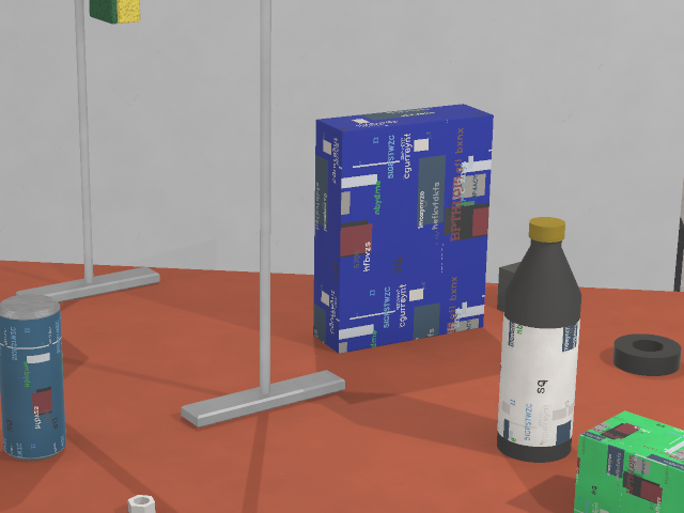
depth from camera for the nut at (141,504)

122 cm.

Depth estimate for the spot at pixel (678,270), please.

289 cm.

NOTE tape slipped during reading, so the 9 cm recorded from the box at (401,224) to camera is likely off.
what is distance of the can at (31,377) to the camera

129 cm.

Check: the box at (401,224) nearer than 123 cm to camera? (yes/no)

No.

